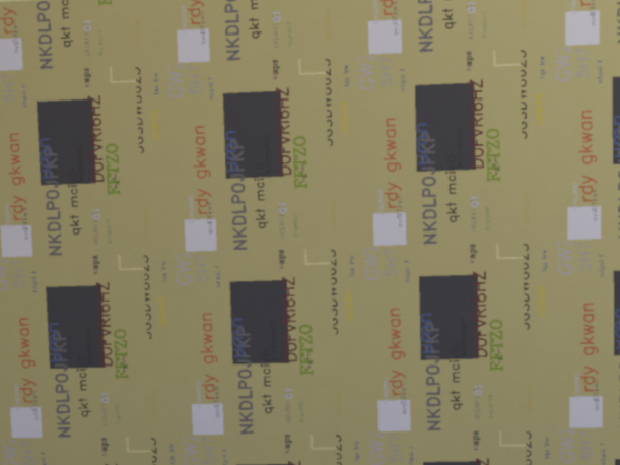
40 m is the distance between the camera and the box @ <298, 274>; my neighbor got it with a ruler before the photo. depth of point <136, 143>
39.9 centimetres
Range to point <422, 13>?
39.5 centimetres
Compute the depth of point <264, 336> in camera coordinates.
40.3 centimetres
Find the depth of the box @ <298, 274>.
Roughly 40.2 centimetres. The 40 m figure must have the wrong number or unit.
